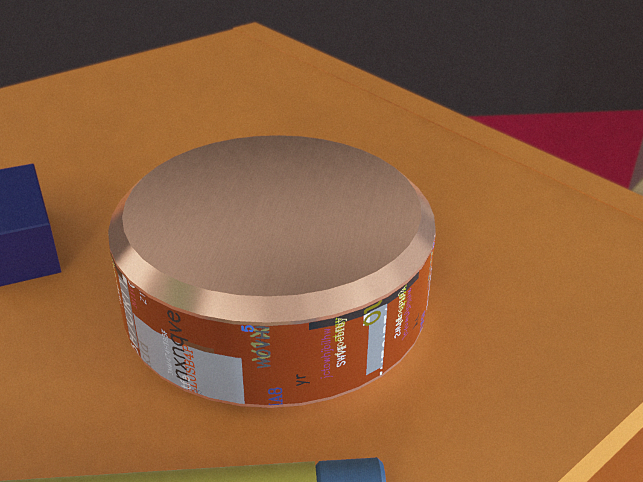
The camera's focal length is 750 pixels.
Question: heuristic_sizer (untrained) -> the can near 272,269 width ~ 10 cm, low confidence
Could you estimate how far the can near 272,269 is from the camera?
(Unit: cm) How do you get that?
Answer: Actual span ≈ 7.7 cm
Edge pixels: (116, 282), (432, 259)
Apparent span = √((432 − 116)² + (282 − 259)²) = 317 px
Depth = focal length × actual span ÷ apparent span = 750 × 7.7 ÷ 317 = 18.2 cm
